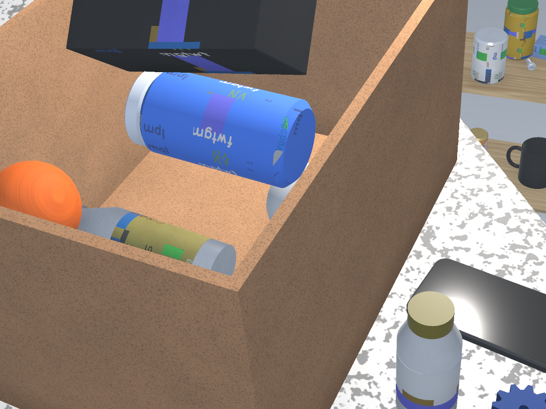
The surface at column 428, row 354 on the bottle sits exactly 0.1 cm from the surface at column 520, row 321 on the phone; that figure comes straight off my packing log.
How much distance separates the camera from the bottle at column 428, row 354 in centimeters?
Roughly 56.6 cm

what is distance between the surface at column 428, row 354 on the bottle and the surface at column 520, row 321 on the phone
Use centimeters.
Roughly 13.7 cm. The 0.1 cm figure must have the wrong number or unit.

